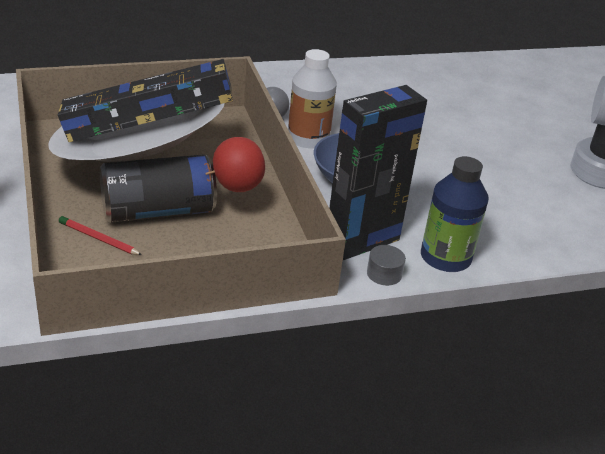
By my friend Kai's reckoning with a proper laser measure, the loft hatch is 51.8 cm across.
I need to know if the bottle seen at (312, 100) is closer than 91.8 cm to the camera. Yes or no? no
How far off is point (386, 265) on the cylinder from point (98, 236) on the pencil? 31.1 cm
